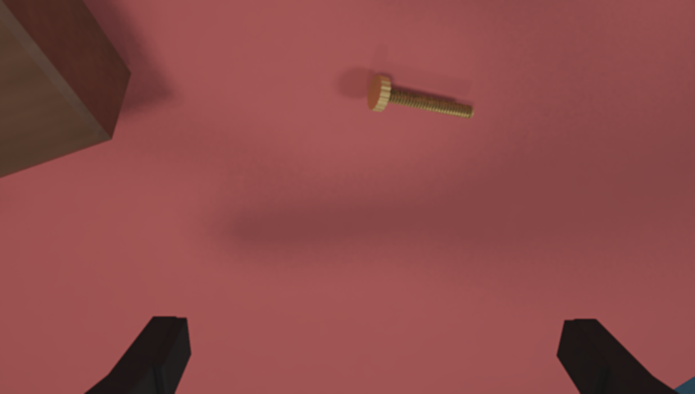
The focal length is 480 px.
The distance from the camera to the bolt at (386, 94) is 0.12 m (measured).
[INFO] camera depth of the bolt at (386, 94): 0.12 m
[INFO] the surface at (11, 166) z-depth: 0.09 m
